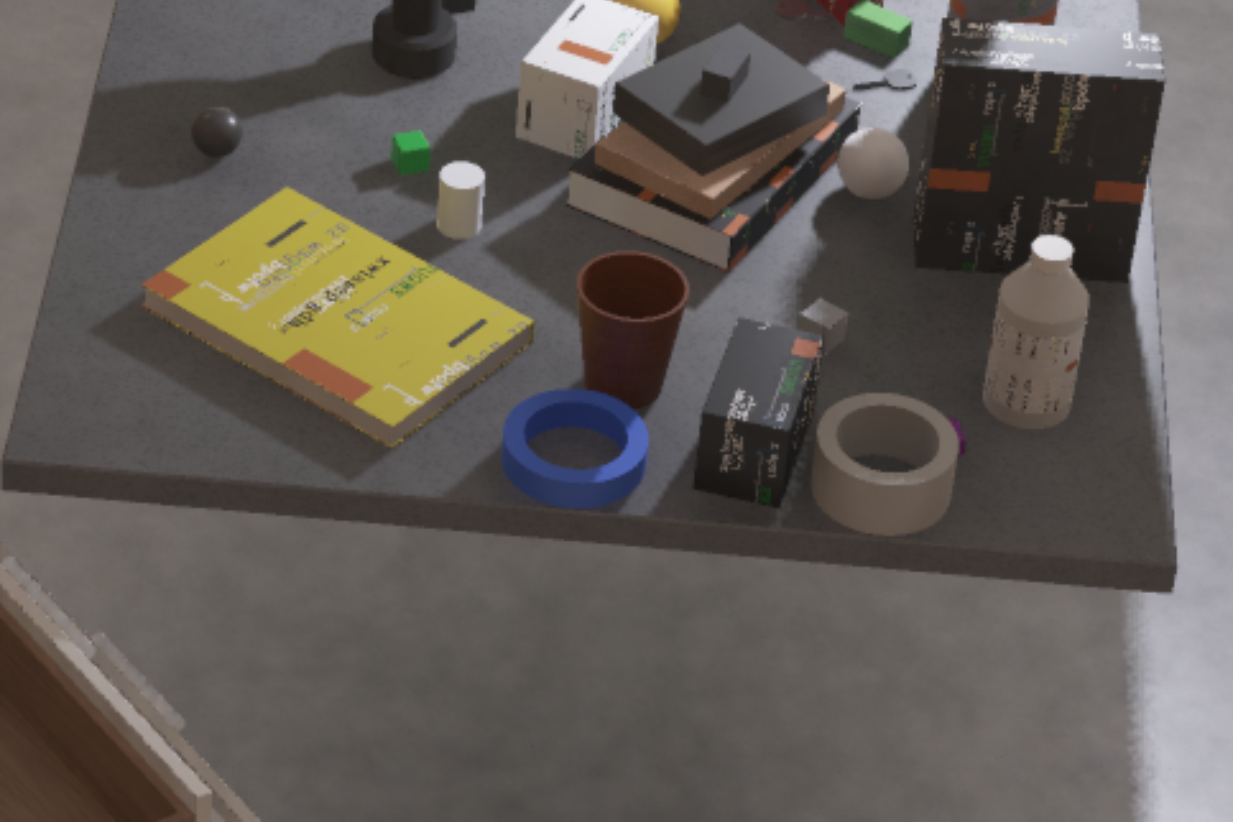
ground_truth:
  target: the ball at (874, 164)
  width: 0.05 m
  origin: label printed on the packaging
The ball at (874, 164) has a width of 0.05 m.
